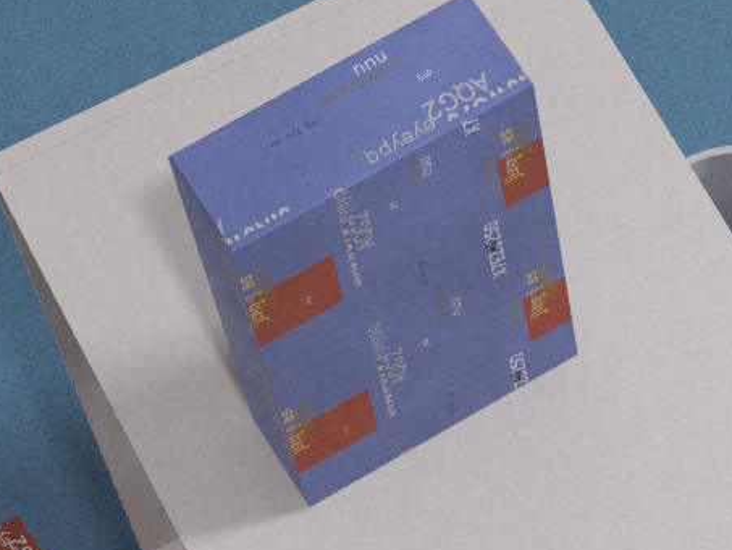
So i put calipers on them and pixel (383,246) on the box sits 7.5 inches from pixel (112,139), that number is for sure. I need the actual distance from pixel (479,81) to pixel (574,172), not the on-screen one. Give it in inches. approx. 6.8 inches
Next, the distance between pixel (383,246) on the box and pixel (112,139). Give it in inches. 7.5 inches
